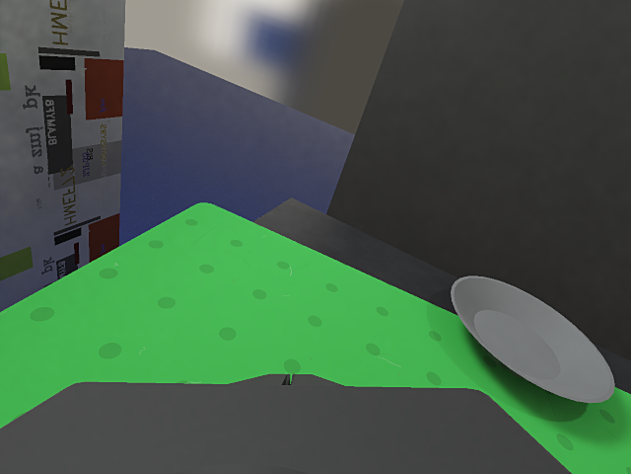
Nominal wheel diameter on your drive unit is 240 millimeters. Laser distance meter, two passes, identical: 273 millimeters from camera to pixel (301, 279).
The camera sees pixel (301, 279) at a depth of 273 millimeters.
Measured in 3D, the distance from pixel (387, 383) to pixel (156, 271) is 164 millimeters.
